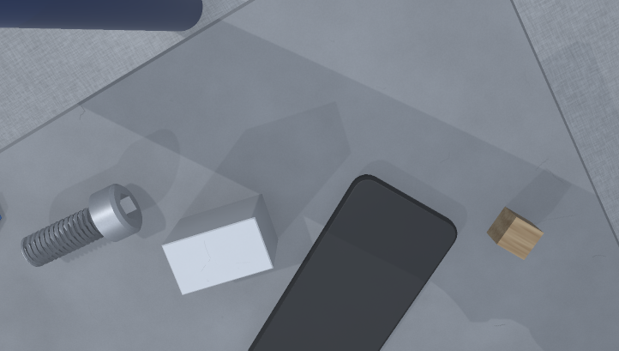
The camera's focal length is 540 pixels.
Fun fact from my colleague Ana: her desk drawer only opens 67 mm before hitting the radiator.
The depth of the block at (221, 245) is 288 mm.
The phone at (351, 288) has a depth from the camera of 334 mm.
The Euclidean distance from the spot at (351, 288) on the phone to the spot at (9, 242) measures 212 mm.
